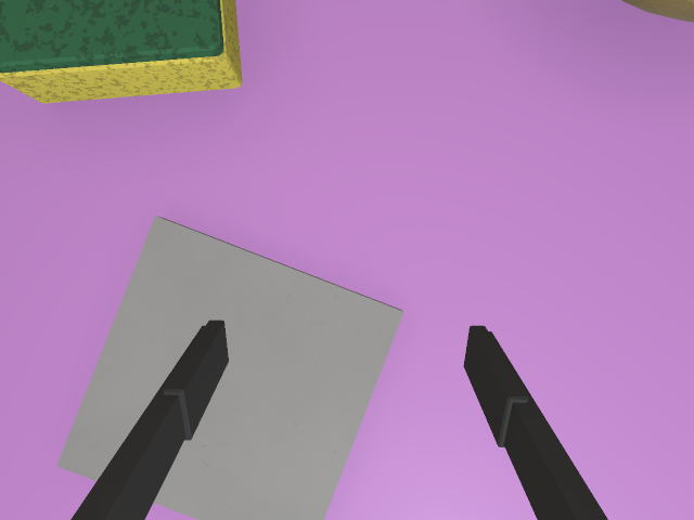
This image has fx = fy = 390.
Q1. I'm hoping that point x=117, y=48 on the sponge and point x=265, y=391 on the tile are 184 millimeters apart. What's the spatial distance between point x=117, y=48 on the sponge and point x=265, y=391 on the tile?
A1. Around 136 millimeters, point to point.

